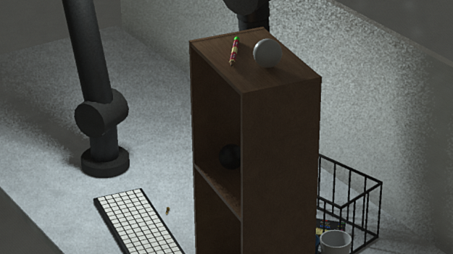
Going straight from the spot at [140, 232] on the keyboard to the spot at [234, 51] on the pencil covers 0.66 meters.
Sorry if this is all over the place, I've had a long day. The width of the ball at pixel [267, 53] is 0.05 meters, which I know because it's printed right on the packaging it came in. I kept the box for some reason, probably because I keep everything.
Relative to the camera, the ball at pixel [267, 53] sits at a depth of 2.06 meters.
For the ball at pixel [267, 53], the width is 0.05 meters.
